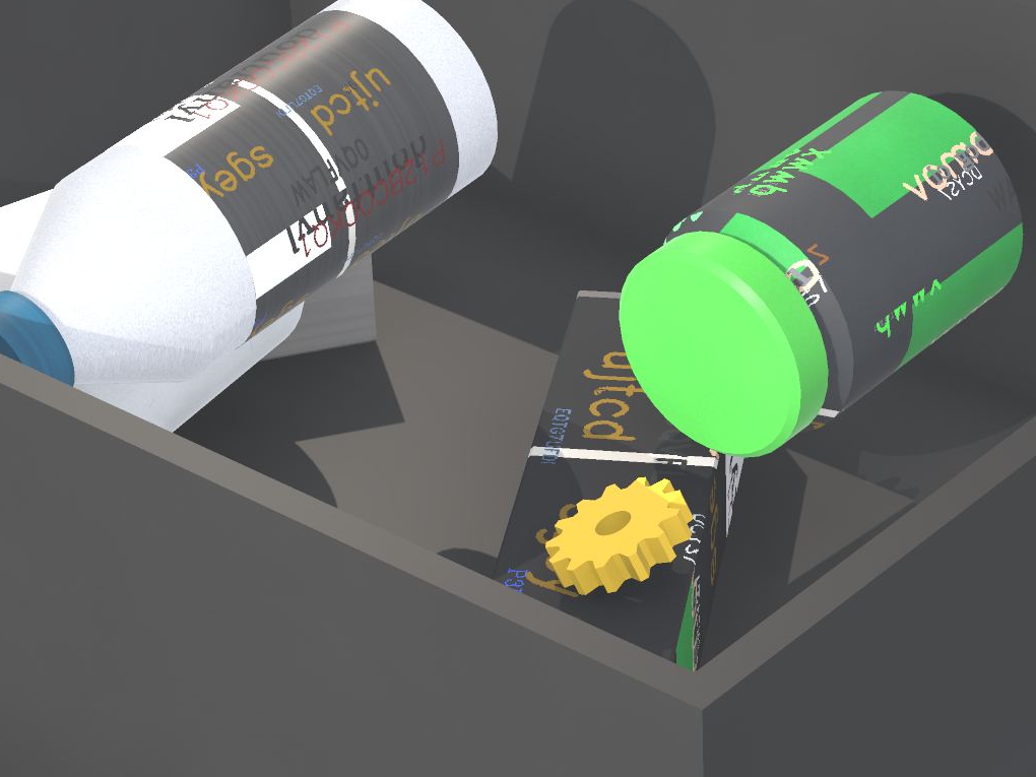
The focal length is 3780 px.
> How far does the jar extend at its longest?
10.9 centimetres
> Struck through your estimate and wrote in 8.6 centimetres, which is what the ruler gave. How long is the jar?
8.6 centimetres
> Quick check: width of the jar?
4.9 centimetres
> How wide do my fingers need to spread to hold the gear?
2.8 centimetres
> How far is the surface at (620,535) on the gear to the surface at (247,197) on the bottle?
9.8 centimetres
